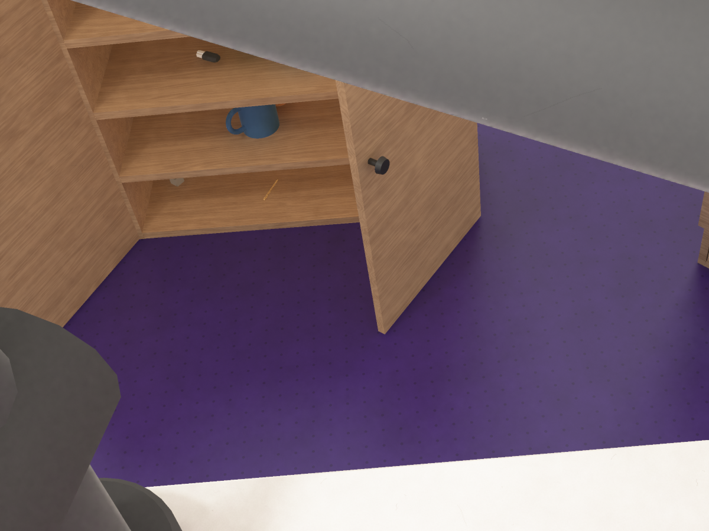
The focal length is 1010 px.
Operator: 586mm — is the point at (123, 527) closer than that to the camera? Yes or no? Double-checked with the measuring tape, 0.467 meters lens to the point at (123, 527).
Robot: yes
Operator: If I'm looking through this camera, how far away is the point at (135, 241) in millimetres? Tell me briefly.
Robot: 1761mm from the camera.
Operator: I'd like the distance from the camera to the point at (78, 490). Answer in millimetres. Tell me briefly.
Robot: 416mm.
